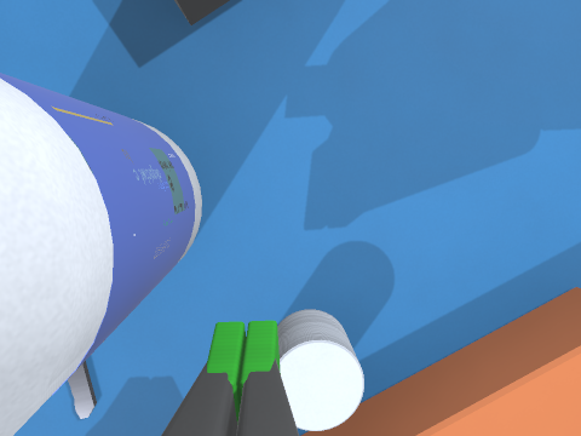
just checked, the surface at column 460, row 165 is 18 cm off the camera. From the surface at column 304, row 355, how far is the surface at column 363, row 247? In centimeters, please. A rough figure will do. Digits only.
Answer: 5
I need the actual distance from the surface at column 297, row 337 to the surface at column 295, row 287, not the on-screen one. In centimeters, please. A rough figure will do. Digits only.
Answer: 3
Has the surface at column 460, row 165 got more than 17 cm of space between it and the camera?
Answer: Yes
